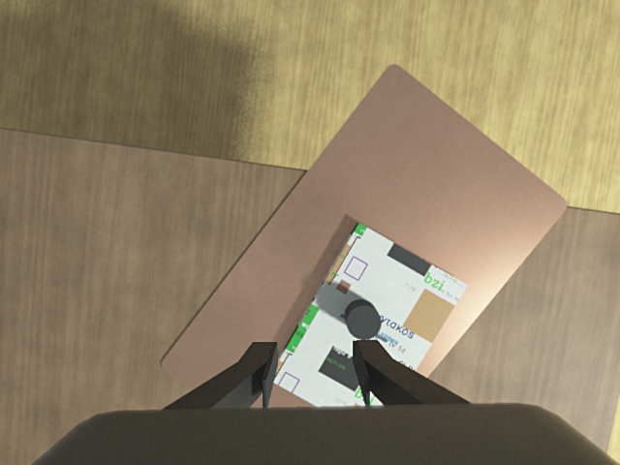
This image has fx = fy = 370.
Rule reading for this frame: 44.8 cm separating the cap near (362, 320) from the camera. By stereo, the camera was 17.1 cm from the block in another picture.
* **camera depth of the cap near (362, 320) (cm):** 44.8
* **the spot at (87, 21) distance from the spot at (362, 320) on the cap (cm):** 129.4
